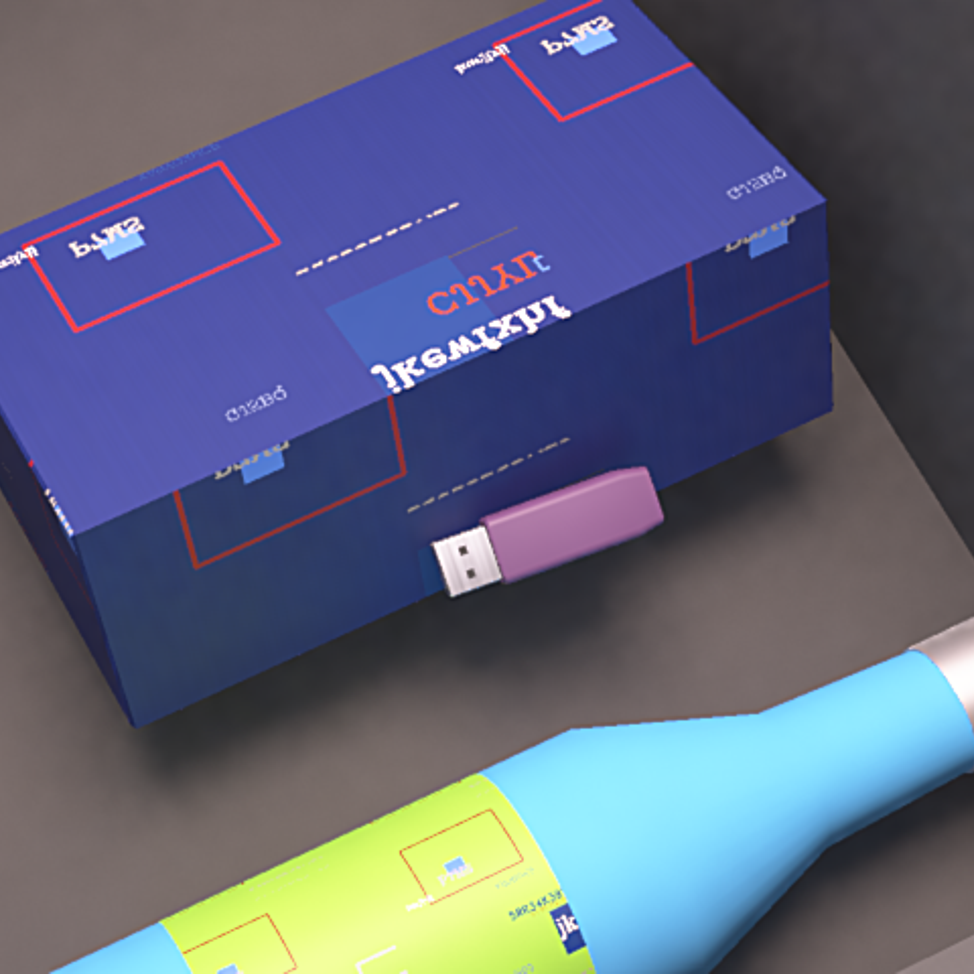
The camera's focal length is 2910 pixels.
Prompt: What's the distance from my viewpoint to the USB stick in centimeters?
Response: Estimated at 62.4 centimeters.

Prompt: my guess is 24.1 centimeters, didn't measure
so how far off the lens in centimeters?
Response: Estimated at 62.4 centimeters.

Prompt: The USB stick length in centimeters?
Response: I'd say 5 centimeters.

